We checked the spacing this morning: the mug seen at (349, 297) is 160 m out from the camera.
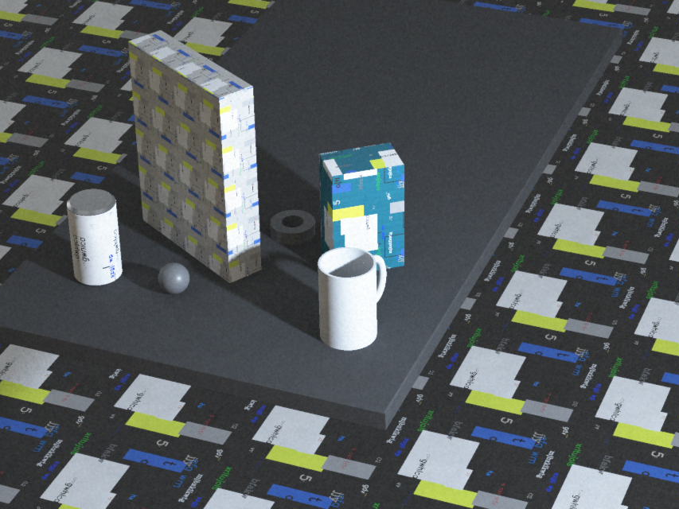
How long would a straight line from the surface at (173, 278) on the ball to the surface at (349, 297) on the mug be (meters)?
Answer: 0.27 m
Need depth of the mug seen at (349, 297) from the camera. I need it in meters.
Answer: Roughly 2.52 m. The 160 m figure must have the wrong number or unit.
